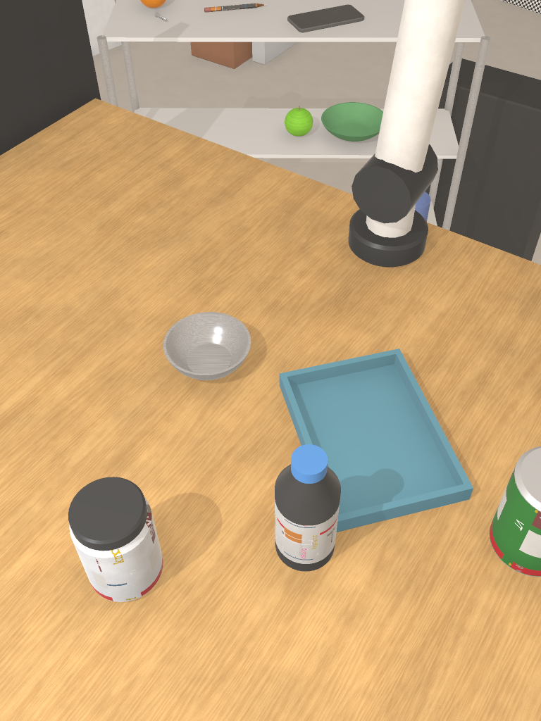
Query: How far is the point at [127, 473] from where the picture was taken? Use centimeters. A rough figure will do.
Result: The depth of the point at [127, 473] is 76 cm.
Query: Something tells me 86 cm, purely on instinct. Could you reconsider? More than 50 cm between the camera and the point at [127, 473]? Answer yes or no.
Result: yes
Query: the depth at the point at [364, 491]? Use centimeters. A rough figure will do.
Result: The point at [364, 491] is at a depth of 74 cm.
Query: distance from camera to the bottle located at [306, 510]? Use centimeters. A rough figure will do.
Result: The camera is separated from the bottle located at [306, 510] by 61 cm.
